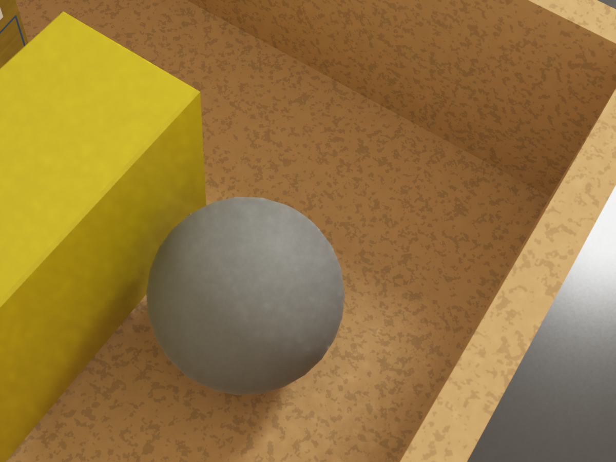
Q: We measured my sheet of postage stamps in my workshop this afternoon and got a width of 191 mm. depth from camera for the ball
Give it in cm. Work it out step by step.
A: Real span ≈ 5.1 cm
Endpoints: (156, 340), (334, 251)
Apparent span = √((334 − 156)² + (340 − 251)²) = 199 px
Focal length ≈ 890 px
Distance from the camera = focal length × real span ÷ apparent span = 890 × 5.1 ÷ 199 = 22.8 cm
